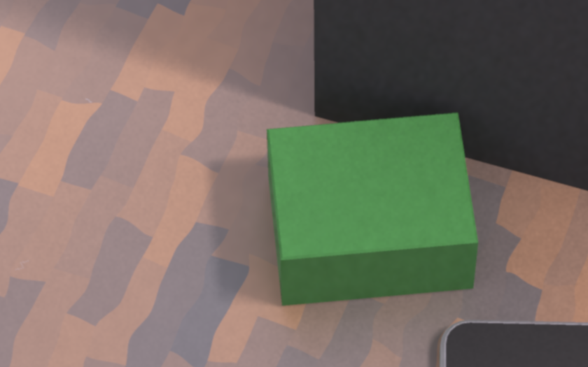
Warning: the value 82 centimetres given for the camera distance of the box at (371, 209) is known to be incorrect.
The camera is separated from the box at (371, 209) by 87 centimetres.
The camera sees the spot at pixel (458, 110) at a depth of 89.7 centimetres.
